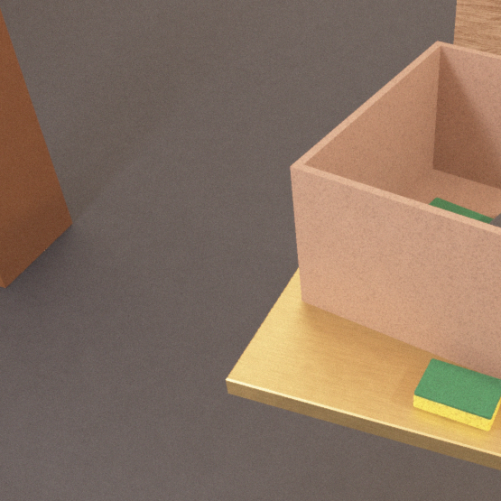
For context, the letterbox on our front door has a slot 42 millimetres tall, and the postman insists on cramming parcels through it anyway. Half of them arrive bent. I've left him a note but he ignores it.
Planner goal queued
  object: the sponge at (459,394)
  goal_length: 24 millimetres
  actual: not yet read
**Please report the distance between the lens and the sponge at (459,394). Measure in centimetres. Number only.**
91.7

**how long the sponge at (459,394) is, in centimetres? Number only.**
9.9

